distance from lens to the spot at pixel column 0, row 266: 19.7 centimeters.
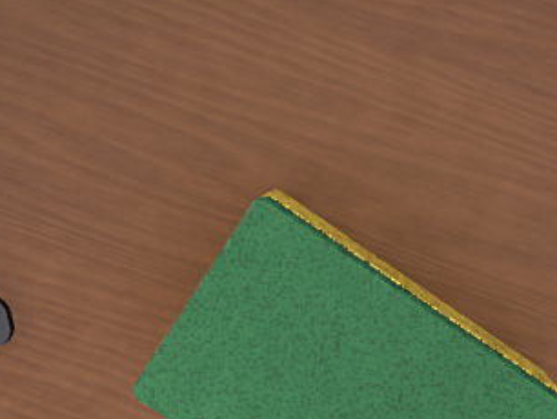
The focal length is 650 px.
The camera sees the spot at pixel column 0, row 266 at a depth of 19.7 centimeters.
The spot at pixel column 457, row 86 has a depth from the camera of 17.7 centimeters.
